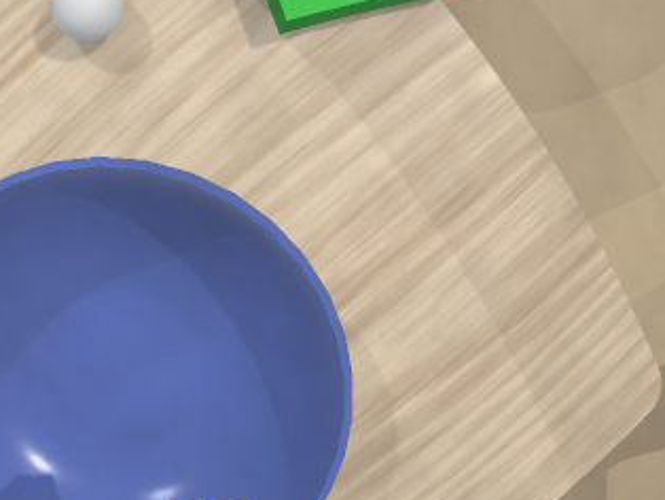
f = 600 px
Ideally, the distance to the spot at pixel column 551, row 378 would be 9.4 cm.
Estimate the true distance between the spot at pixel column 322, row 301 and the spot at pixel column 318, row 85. 9.3 cm.
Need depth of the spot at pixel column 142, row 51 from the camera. 21.5 cm.
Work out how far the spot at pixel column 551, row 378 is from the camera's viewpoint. 27 cm.
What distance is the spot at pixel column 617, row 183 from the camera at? 26.8 cm.
